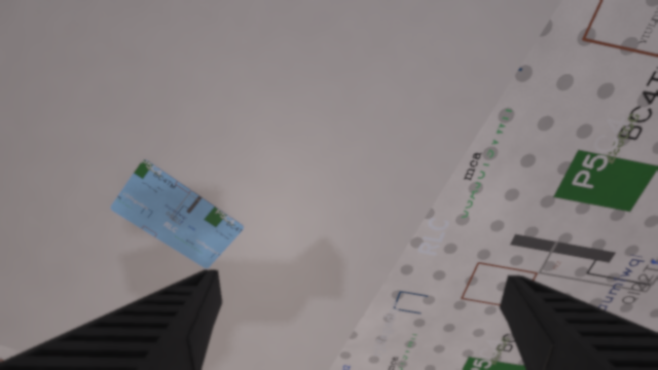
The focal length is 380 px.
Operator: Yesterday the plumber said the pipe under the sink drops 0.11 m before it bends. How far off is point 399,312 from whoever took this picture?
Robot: 0.32 m
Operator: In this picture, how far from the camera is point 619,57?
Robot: 0.23 m
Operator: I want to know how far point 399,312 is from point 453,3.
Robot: 0.24 m
